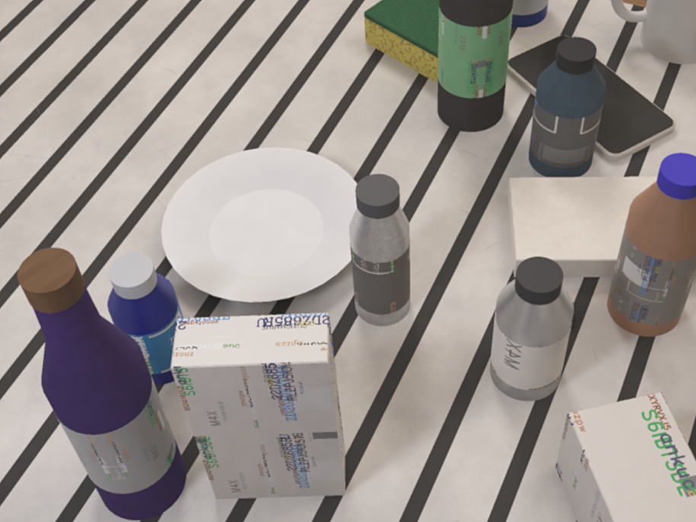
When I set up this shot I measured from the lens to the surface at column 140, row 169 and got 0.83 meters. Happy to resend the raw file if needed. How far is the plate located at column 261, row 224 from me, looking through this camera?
0.778 meters from the camera.
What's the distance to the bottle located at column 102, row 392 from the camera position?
0.524 meters.
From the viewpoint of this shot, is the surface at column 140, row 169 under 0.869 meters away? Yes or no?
yes
